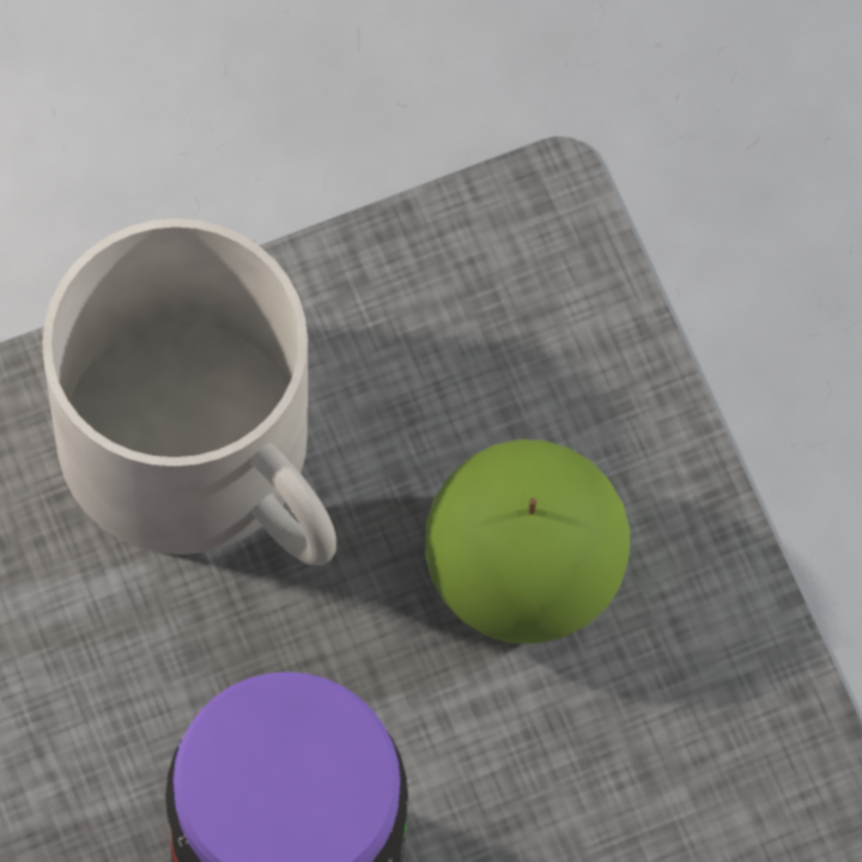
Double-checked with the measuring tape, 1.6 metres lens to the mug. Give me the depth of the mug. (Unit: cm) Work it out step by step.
Depth ≈ 160.0 cm (from the question)
Answer: 160.0 cm
